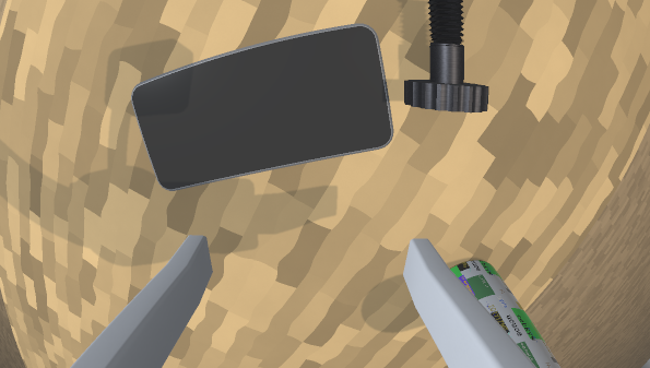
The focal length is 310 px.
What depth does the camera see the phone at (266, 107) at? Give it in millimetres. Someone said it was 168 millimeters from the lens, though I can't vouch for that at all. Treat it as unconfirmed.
~177 millimeters

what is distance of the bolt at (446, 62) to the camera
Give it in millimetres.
~147 millimeters

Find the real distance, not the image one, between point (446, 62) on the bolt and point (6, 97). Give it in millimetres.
~342 millimeters

